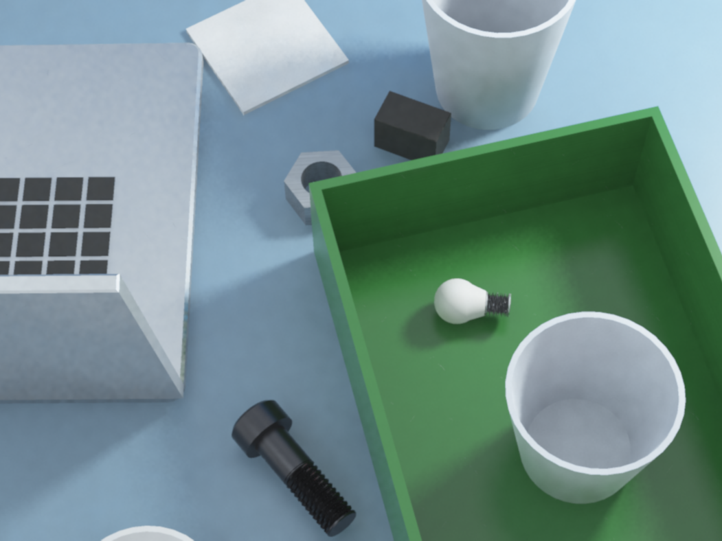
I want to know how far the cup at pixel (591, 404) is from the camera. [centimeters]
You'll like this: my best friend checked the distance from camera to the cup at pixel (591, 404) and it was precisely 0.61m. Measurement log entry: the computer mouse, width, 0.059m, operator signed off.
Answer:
61 centimeters
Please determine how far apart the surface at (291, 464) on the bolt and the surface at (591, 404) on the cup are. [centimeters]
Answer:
12.4 centimeters
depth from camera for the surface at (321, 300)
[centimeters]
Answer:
64 centimeters
